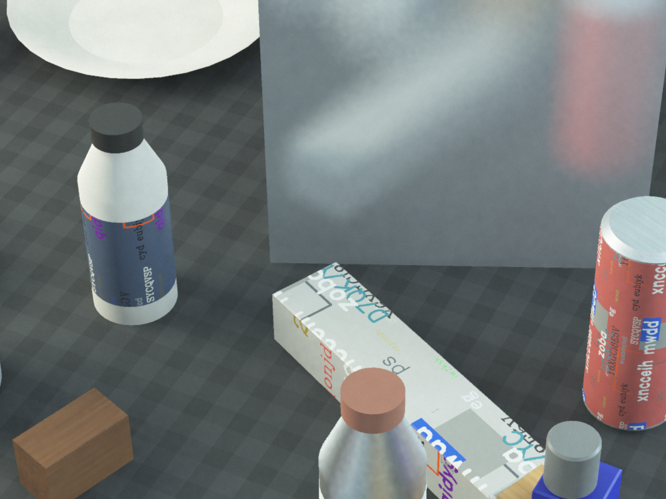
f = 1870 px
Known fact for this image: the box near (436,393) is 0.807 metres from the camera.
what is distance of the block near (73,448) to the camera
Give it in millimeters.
In camera coordinates, the block near (73,448) has a depth of 788 millimeters.
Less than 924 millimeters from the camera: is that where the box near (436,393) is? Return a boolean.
true
